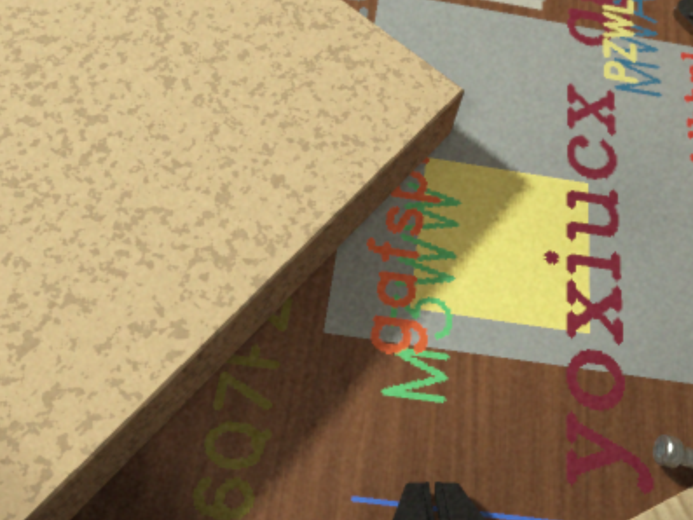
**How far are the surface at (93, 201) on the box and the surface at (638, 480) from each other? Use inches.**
roughly 7.1in

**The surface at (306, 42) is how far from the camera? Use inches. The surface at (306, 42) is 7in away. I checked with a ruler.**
7in

